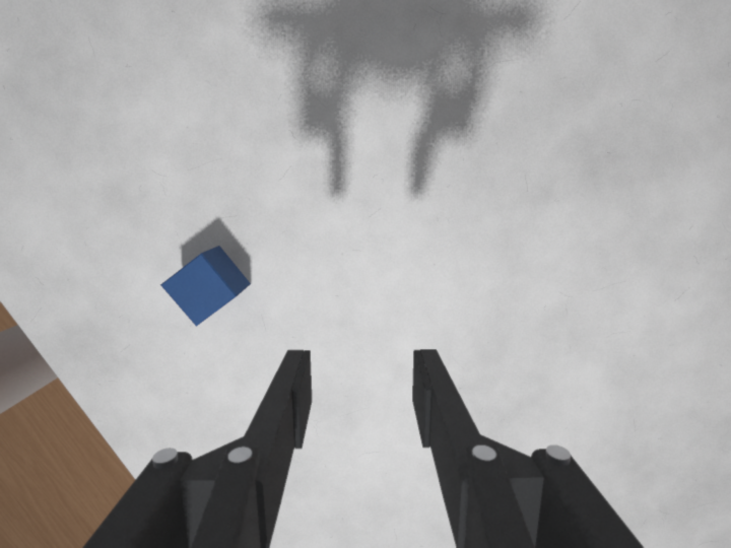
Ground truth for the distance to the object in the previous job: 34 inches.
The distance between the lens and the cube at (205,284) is 9 inches.
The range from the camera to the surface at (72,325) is 10 inches.
